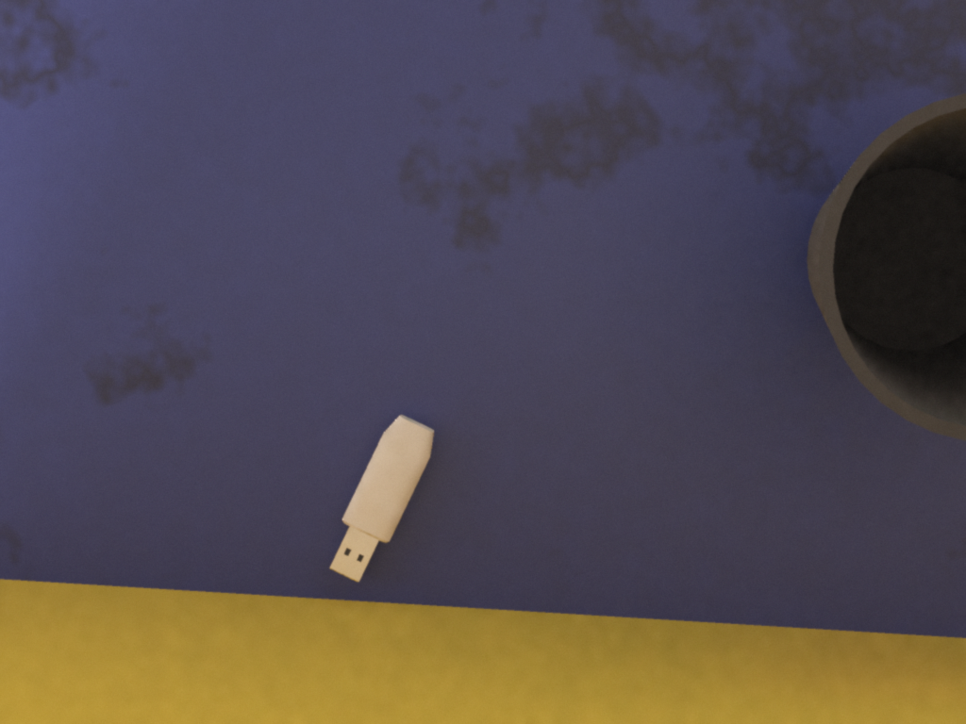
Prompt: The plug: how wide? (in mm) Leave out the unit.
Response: 13

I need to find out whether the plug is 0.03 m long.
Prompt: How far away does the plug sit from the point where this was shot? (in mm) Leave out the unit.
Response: 665

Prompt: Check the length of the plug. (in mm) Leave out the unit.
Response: 42

